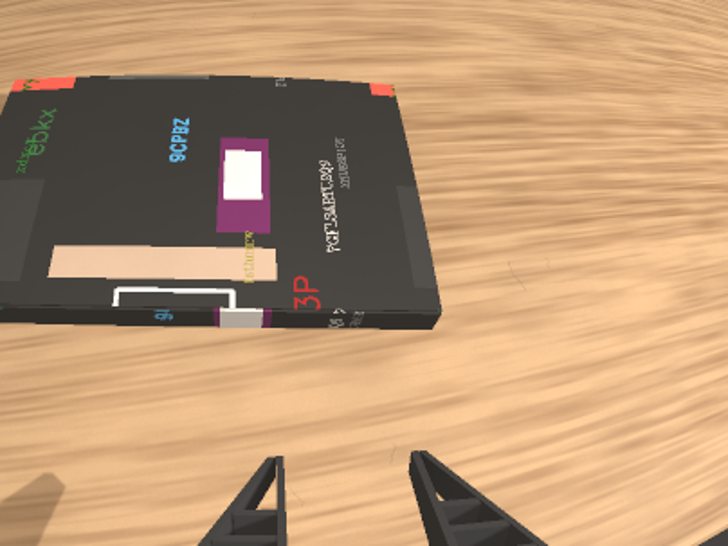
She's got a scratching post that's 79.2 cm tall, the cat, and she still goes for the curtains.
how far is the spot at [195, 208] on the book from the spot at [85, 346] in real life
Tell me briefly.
Approximately 7.4 cm.
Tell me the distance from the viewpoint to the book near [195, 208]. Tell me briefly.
The camera is 24.4 cm from the book near [195, 208].
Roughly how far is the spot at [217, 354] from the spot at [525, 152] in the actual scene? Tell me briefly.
~20.8 cm
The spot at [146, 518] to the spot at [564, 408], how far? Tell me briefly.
Around 17.4 cm.
